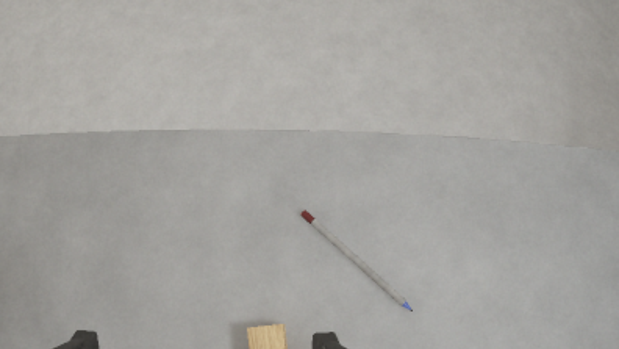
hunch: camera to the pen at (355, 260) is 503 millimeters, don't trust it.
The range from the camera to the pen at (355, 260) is 374 millimeters.
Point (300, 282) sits 375 millimeters from the camera.
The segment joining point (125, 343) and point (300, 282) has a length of 183 millimeters.
